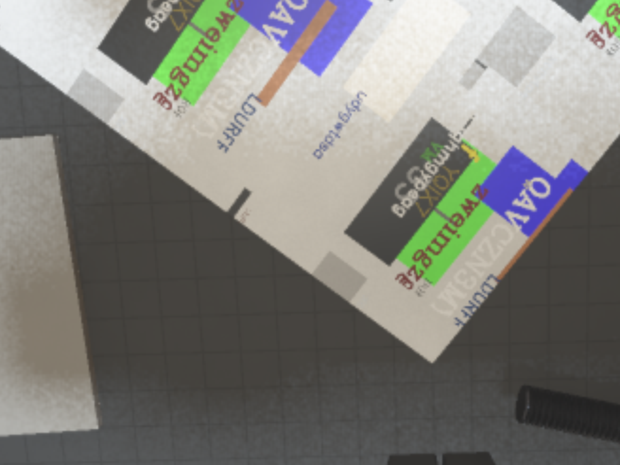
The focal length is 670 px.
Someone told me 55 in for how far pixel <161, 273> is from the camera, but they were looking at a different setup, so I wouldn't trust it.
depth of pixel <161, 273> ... 7.2 in
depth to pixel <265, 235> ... 7 in
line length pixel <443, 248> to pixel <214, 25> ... 3.2 in
